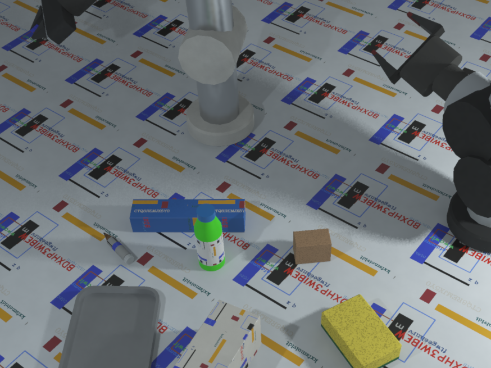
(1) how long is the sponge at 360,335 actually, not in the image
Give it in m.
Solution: Roughly 0.119 m.
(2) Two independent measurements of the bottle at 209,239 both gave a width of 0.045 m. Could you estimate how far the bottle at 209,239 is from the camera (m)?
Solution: Roughly 1.198 m.
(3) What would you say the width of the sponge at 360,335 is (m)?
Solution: Roughly 0.082 m.
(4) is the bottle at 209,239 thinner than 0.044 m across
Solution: Nope.
